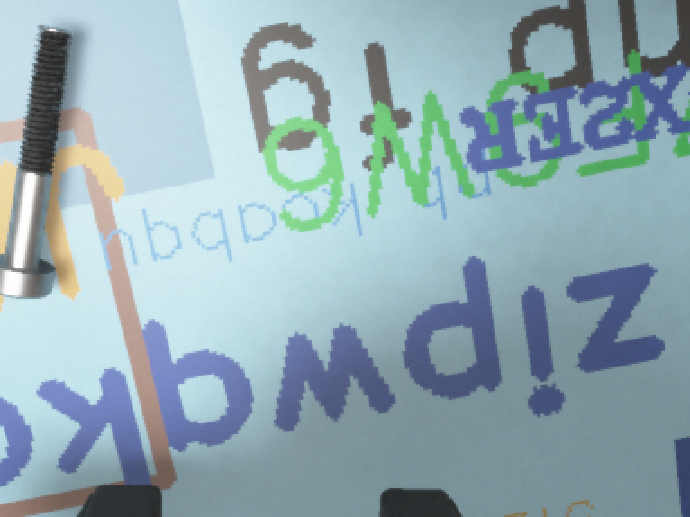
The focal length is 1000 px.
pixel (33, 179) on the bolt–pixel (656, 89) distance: 3.5 inches
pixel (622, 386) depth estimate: 6.1 inches
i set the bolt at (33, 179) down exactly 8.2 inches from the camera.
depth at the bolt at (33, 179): 8.2 inches
